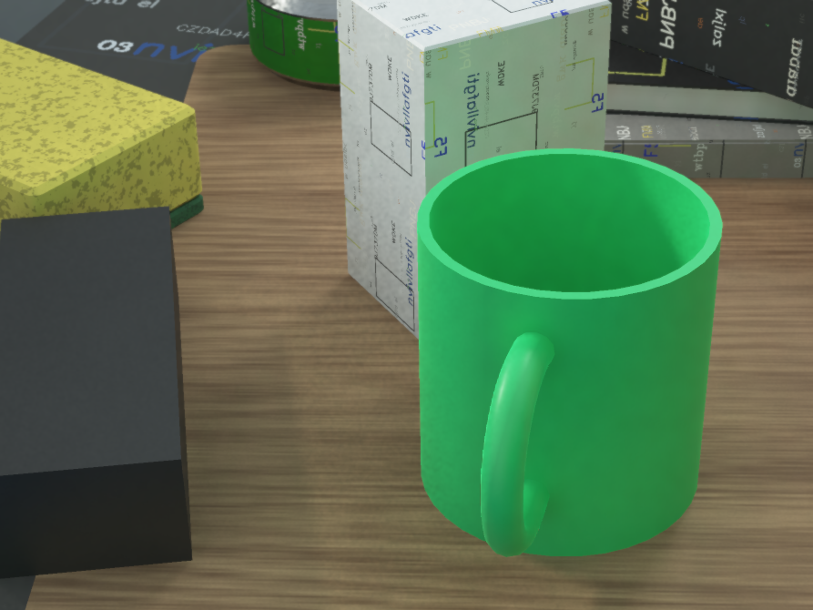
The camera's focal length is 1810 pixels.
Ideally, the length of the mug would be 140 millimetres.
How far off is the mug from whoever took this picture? Roughly 426 millimetres.
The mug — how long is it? Roughly 107 millimetres.
